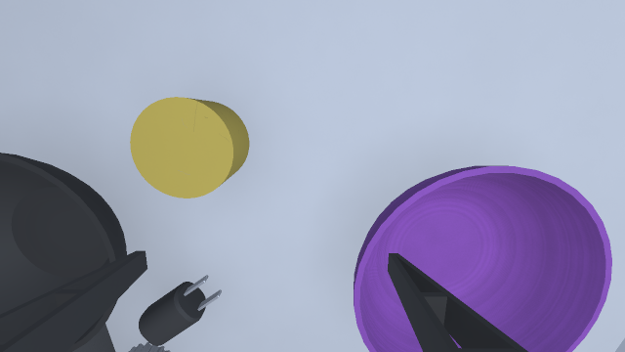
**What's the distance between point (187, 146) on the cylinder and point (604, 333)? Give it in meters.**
Straight-line distance, point (187, 146) on the cylinder to point (604, 333): 0.305 m.

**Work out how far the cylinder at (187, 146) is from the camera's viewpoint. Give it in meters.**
Measured from the camera, the cylinder at (187, 146) is 0.124 m away.

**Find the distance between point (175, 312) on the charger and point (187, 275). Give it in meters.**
Point (175, 312) on the charger and point (187, 275) are 0.026 m apart.

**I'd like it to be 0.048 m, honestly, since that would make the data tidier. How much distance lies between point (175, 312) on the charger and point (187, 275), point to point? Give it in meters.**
Straight-line distance, point (175, 312) on the charger to point (187, 275): 0.026 m.

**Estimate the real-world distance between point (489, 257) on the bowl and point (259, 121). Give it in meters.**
Measured point to point, point (489, 257) on the bowl and point (259, 121) are 0.168 m apart.

